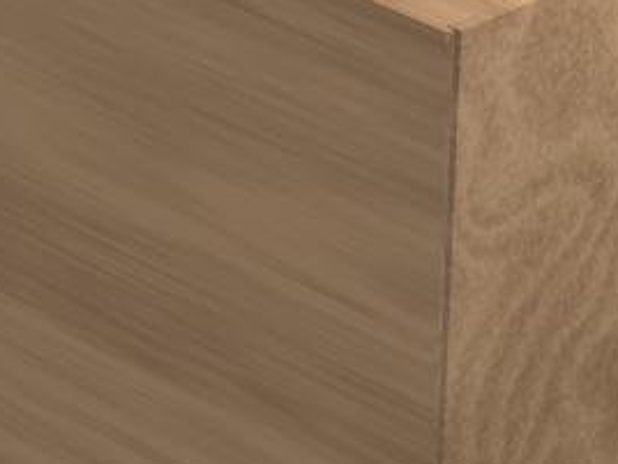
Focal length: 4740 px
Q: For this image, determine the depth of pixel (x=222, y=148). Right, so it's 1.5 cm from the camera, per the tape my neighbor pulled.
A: It looks closer to 1.52 m, so I'd double-check that 1.5 cm.
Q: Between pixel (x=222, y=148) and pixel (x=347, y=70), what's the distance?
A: 0.07 m.
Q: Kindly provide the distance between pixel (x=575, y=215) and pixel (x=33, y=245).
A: 0.21 m.
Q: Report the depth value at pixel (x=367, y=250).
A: 1.48 m.
